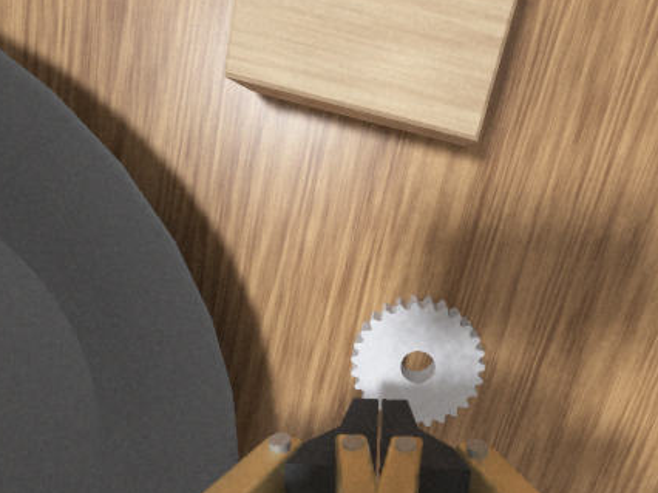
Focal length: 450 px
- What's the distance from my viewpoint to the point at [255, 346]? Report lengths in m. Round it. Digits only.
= 0.15
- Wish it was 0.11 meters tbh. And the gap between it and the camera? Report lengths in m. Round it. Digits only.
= 0.15
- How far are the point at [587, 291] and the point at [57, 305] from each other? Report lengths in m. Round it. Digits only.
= 0.17
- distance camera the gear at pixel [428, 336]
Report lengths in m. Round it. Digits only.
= 0.13
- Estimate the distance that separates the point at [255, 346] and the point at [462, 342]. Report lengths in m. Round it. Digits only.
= 0.07
